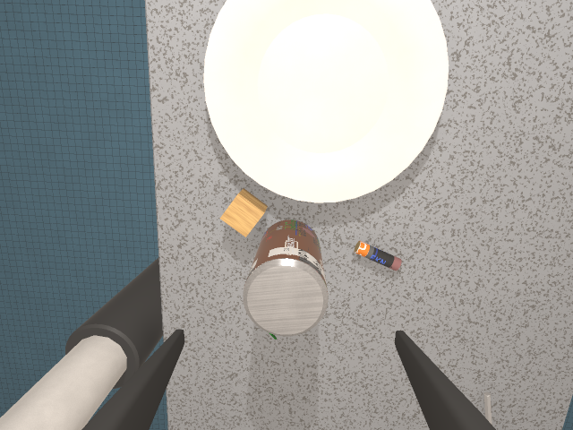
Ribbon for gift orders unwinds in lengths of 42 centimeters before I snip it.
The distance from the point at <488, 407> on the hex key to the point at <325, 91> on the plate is 42 centimeters.
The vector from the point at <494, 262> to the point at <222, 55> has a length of 36 centimeters.
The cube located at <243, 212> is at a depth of 33 centimeters.
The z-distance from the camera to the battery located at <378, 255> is 35 centimeters.
